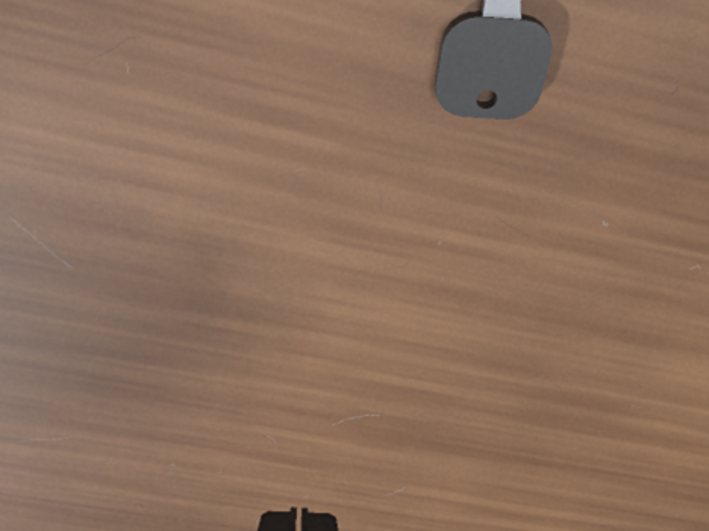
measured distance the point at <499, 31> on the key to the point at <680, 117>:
4.3 cm
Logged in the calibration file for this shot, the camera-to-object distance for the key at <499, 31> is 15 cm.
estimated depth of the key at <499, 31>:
15 cm
